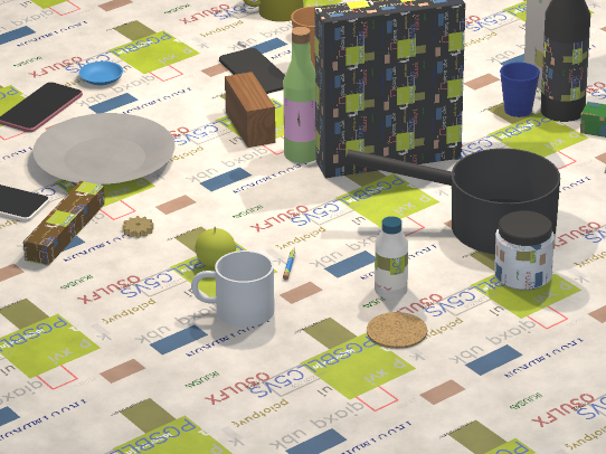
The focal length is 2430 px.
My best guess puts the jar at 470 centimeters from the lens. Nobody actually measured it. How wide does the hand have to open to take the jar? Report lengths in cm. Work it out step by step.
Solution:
Distance ≈ 367.2 cm
Opposite edges: (496, 249), (553, 252)
Span in pixels = √((553 − 496)² + (252 − 249)²) = 57 px
True span = distance × span in pixels ÷ focal length = 367.2 × 57 ÷ 2430 = 8.6 cm
